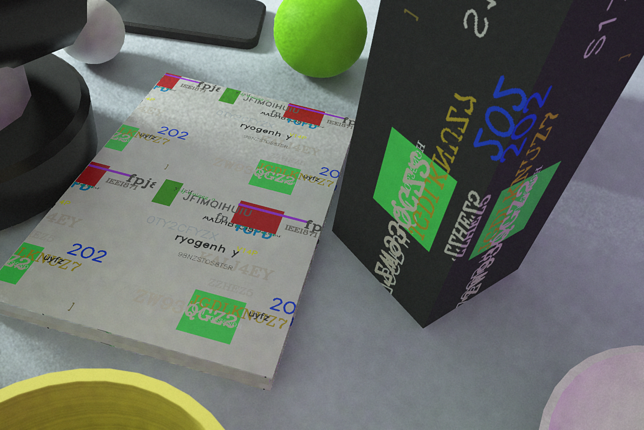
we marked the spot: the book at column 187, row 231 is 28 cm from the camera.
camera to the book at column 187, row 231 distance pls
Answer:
28 cm
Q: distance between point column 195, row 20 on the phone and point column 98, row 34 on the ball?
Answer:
approx. 9 cm
